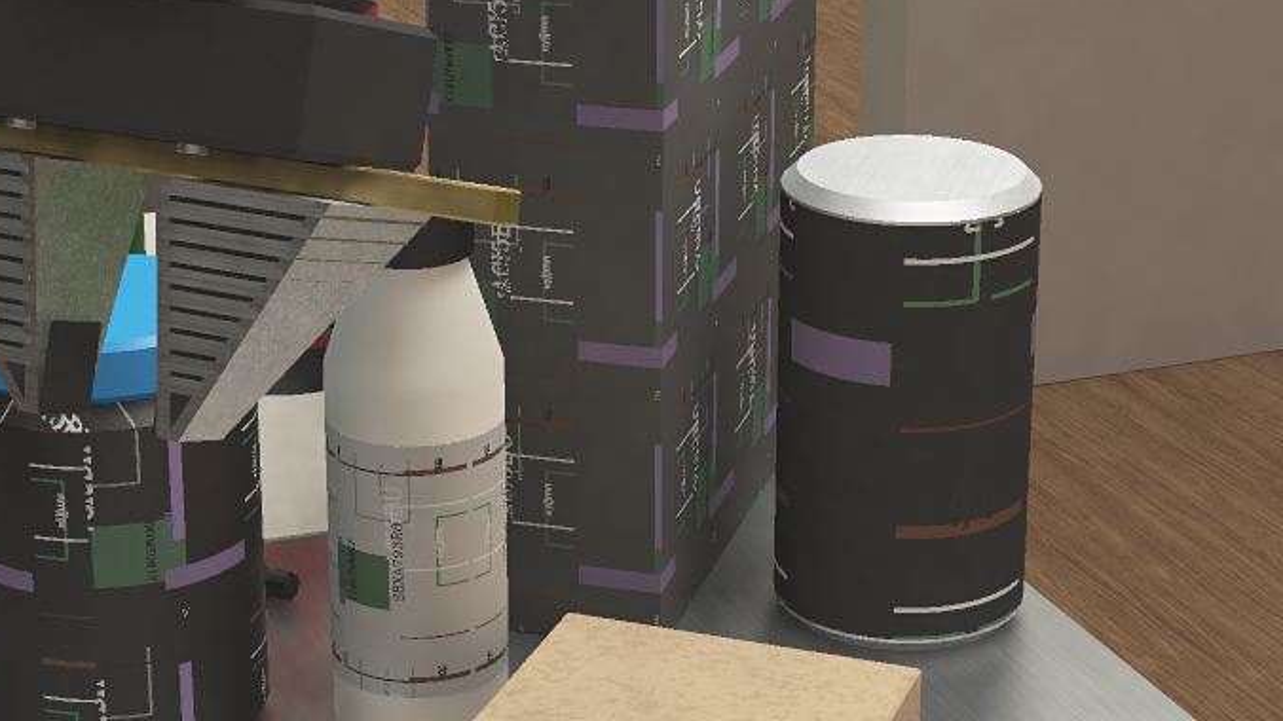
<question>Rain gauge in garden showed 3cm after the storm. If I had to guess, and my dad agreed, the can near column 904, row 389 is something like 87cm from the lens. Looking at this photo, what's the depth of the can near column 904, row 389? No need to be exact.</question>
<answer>It's about 78cm away.</answer>
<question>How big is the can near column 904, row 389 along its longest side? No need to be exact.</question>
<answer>13cm.</answer>
